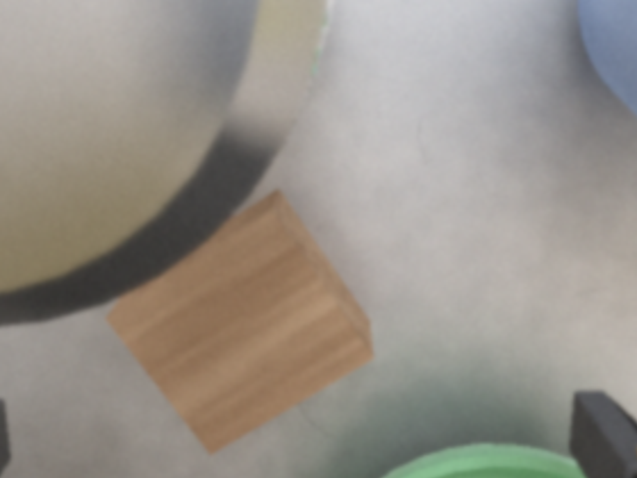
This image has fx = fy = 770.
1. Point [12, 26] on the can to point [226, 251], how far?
Approximately 123 mm.
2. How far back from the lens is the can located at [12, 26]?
That's 47 mm.
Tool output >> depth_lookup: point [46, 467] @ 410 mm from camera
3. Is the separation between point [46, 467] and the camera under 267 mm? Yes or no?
no
